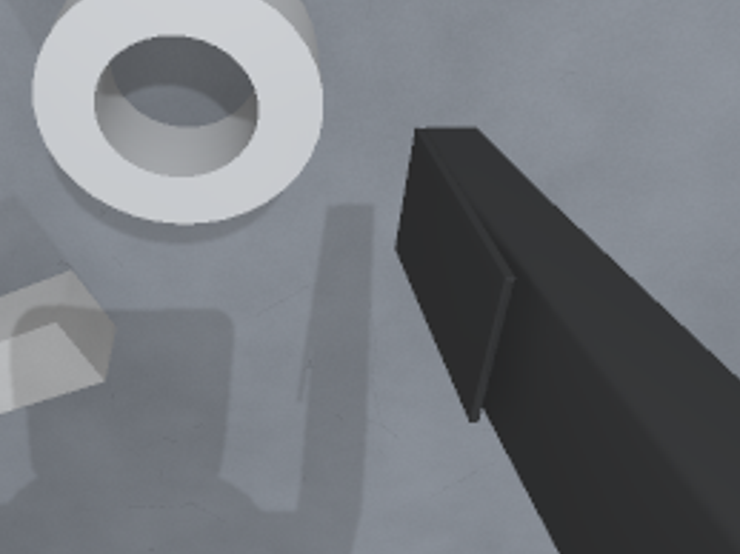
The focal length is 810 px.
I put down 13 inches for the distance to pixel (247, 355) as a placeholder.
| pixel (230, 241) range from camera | 8 inches |
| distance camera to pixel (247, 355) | 9 inches |
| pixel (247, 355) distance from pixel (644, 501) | 6 inches |
